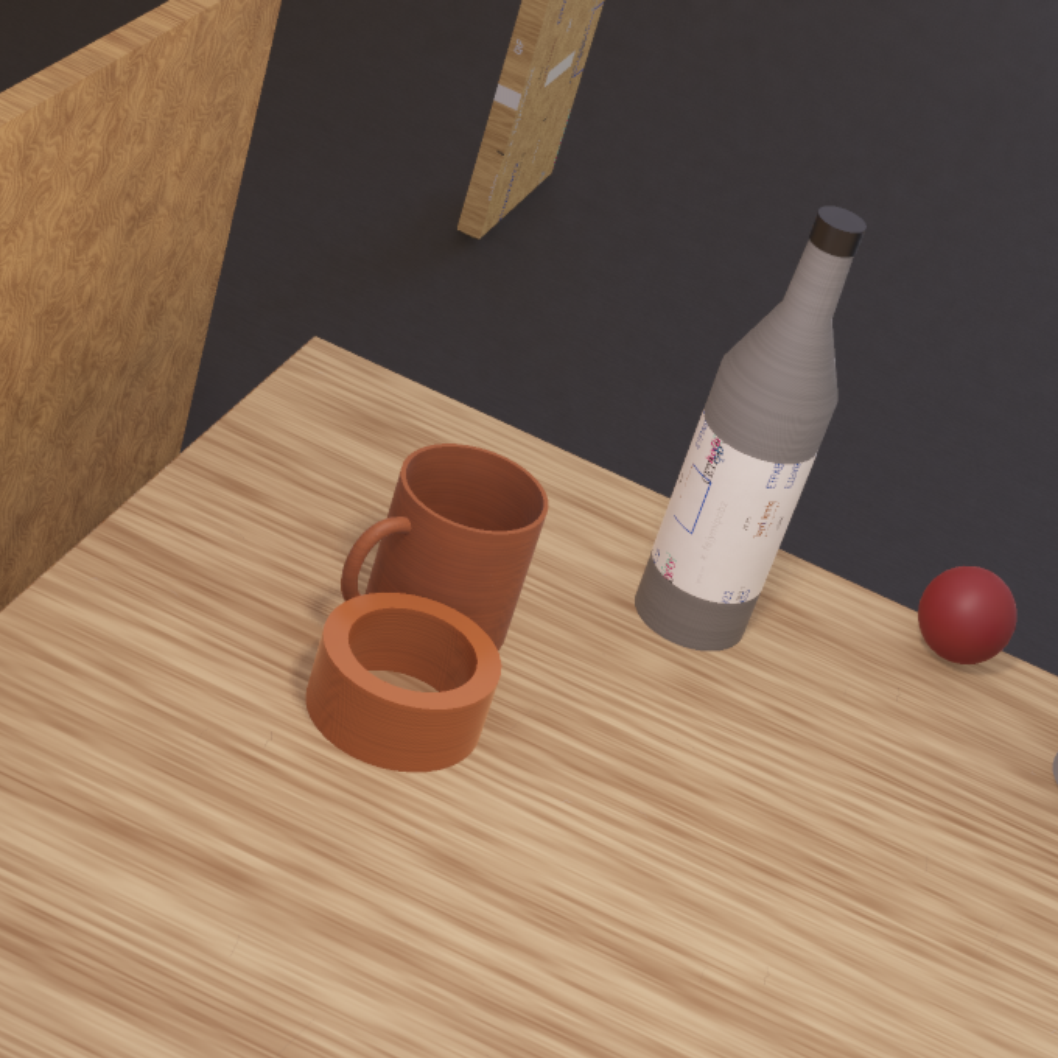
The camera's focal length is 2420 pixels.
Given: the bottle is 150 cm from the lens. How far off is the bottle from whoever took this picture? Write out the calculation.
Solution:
Depth = 150.0 cm (given)
Answer: 150.0 cm
